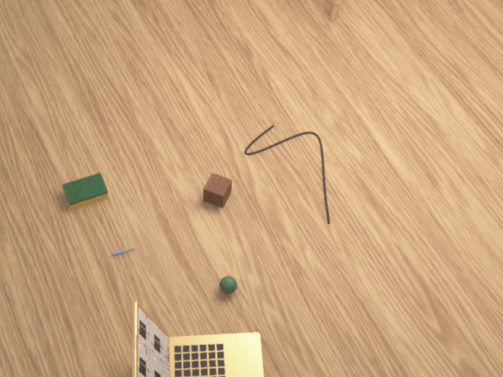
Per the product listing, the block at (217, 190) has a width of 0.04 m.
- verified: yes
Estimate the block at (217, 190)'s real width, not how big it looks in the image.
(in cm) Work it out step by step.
True size = 4.0 cm (given)
There's nothing to calculate: the width is 4.0 cm.
